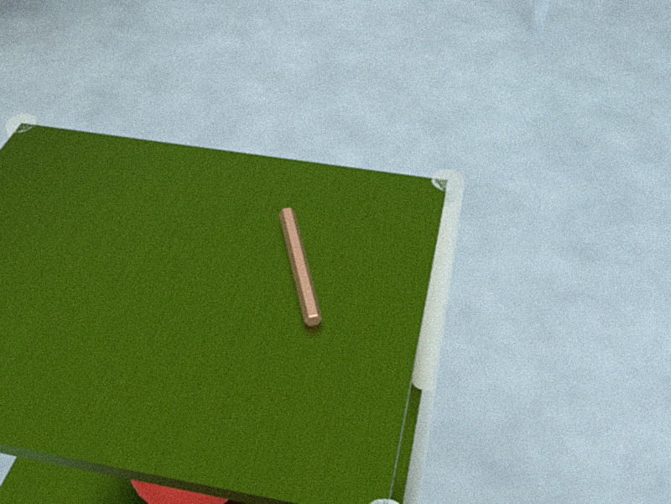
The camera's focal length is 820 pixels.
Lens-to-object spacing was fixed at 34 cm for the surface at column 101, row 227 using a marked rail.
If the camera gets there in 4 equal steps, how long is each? It works out to 8.5 cm.
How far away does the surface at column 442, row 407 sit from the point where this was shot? The depth is 63.5 cm.
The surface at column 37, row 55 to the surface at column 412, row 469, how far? It comes to 72.6 cm.
